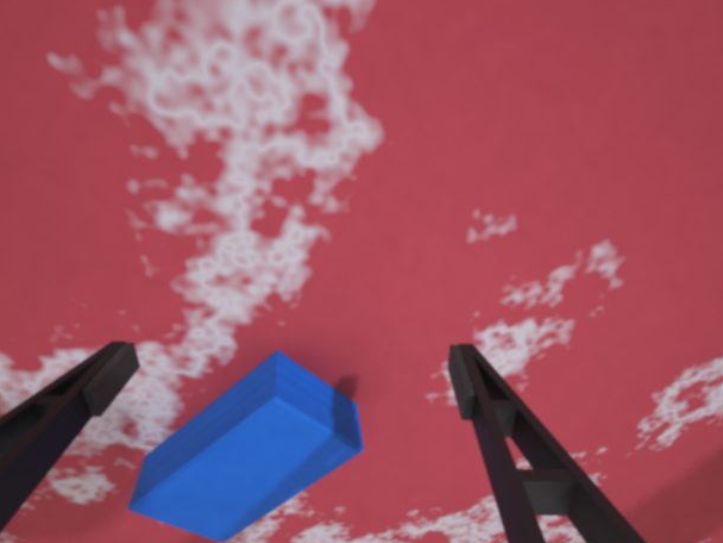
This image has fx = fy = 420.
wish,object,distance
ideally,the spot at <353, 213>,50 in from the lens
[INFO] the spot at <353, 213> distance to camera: 5 in
